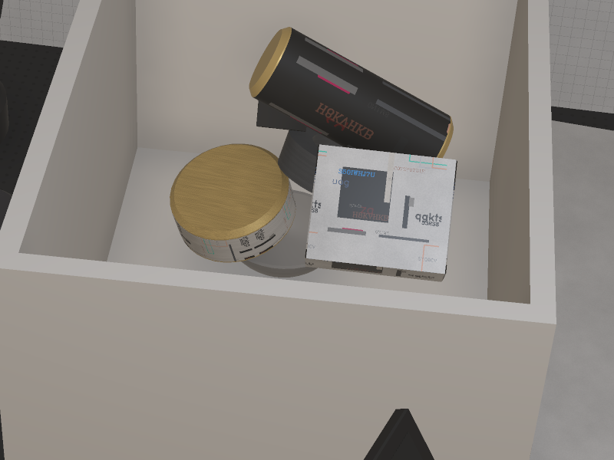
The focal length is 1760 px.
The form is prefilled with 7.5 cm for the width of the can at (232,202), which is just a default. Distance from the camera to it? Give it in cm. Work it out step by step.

True size ≈ 8.4 cm
Opposite edges: (176, 224), (289, 181)
Size in the image = √((289 − 176)² + (224 − 181)²) = 121 px
Depth = focal length × true size ÷ size in the image = 1760 × 8.4 ÷ 121 = 122.2 cm
